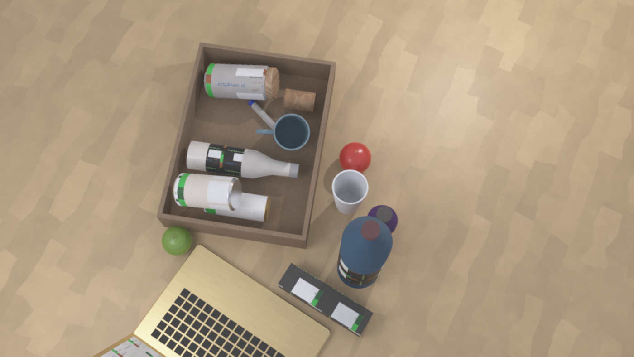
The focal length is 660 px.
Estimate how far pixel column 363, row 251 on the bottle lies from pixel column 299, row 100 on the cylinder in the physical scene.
approximately 455 millimeters

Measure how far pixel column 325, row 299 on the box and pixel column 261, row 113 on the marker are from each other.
approximately 431 millimeters

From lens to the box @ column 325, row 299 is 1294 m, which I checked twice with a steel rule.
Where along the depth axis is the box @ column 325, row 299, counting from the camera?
1294 m can't be right. It looks like about 1294 millimeters.

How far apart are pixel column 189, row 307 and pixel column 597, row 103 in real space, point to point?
approximately 994 millimeters

